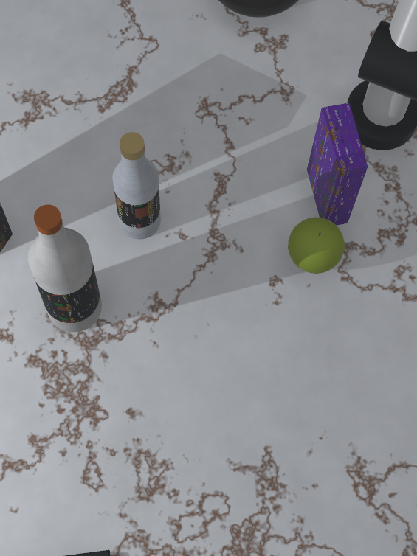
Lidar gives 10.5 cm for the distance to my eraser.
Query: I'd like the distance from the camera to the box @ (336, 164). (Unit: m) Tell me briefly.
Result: Estimated at 1.32m.
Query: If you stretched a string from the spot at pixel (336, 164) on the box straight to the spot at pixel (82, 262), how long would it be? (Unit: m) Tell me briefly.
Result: Just about 0.35m.
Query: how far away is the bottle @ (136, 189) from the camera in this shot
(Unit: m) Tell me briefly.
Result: 1.33m or so.
